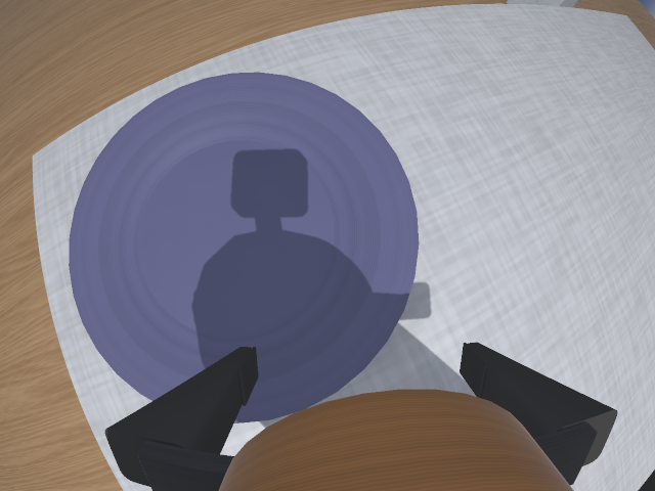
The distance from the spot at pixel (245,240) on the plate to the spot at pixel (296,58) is 16.2 centimeters.
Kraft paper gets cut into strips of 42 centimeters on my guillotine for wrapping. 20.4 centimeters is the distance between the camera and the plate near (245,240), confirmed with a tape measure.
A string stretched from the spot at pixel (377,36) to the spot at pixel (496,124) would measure 13.4 centimeters.
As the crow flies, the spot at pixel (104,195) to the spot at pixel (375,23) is 27.8 centimeters.
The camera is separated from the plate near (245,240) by 20.4 centimeters.
